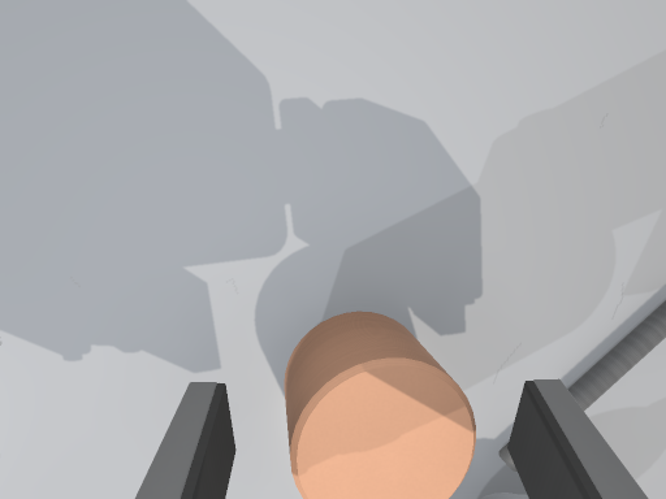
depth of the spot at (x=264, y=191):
11.7 centimeters.
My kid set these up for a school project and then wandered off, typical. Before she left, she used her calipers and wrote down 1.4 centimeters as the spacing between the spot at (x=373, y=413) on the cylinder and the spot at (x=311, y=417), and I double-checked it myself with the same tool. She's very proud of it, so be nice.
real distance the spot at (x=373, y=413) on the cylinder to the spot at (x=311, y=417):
1.4 centimeters.
